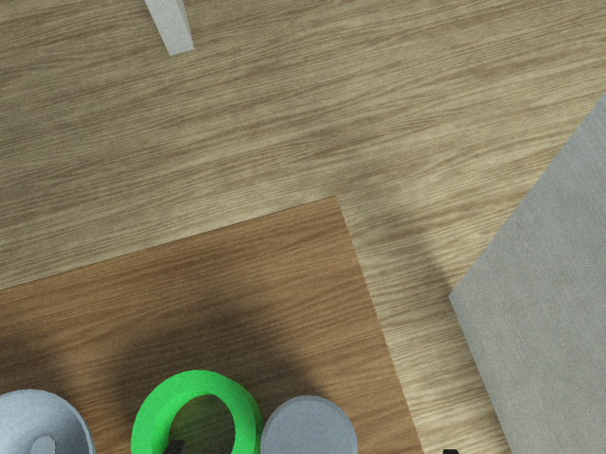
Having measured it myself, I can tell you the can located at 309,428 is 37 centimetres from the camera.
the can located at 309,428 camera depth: 37 centimetres
